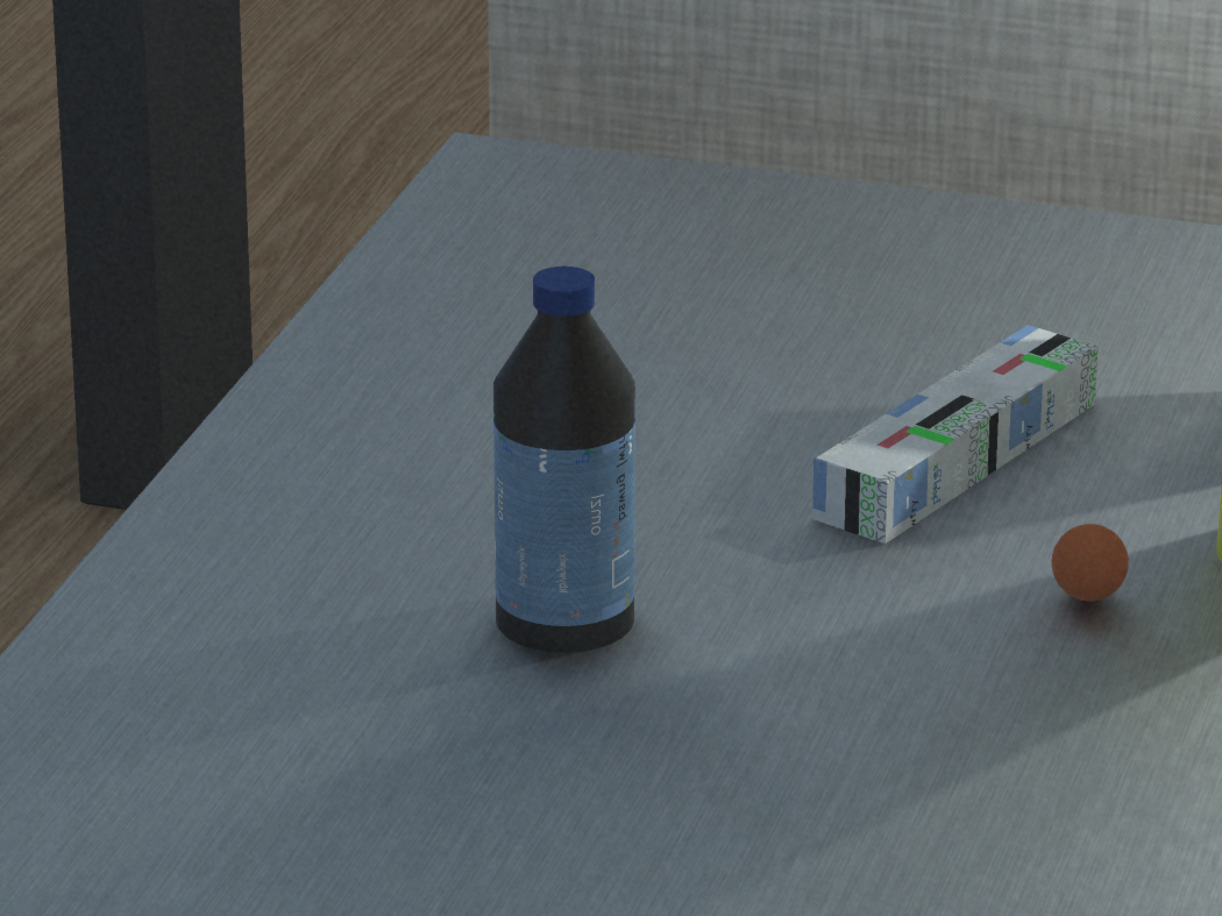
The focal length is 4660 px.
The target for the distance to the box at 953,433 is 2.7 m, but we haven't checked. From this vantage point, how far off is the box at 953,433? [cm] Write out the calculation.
Actual span ≈ 5.8 cm
Edges: (927, 388), (984, 477)
Apparent span = sqrt((984 - 927)^2 + (477 - 388)^2) = 106 px
Depth = focal length * actual span / apparent span = 4660 * 5.8 / 106 = 255.0 cm
